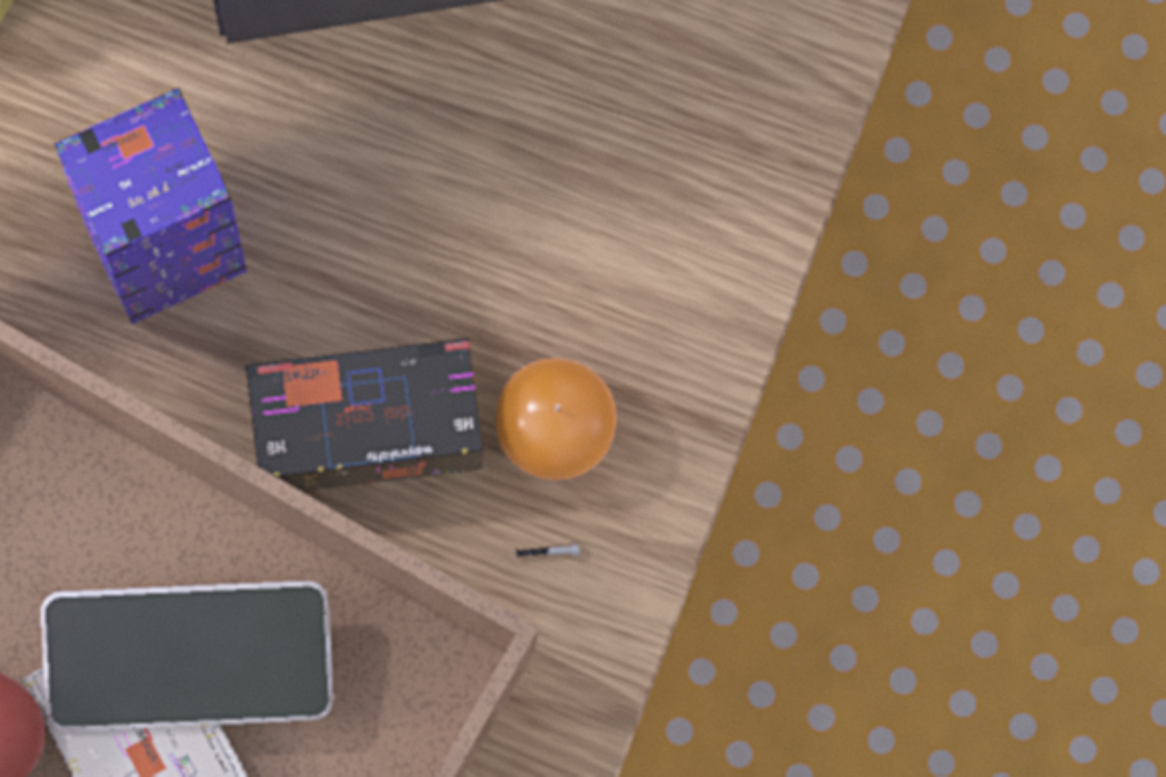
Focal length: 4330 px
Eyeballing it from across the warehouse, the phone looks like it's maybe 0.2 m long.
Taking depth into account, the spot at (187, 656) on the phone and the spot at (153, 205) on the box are 0.27 m apart.
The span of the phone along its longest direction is 0.16 m.
